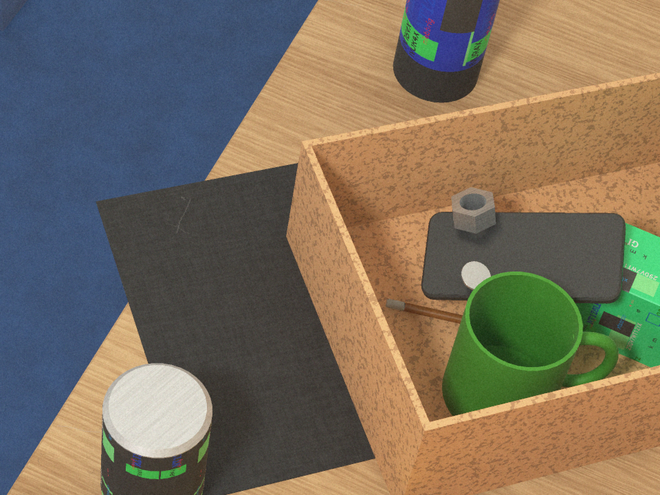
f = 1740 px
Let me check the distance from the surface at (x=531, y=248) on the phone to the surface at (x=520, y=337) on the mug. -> The distance is about 7 centimeters.
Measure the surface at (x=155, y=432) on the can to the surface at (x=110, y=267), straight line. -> About 132.2 centimeters, straight-line.
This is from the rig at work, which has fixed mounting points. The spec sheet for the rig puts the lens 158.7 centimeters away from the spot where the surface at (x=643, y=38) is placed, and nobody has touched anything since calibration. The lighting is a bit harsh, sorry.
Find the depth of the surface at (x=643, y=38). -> The depth is 158.7 centimeters.
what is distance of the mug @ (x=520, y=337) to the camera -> That's 134.1 centimeters.
